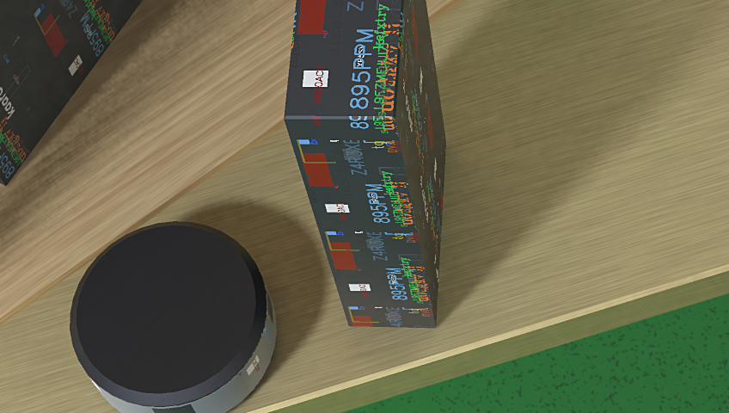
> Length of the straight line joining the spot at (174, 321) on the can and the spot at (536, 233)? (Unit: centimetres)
16.4
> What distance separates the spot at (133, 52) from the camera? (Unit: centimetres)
80.8
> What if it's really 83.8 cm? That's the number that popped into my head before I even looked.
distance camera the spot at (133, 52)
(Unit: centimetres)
80.8
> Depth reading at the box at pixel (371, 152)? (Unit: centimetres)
59.1
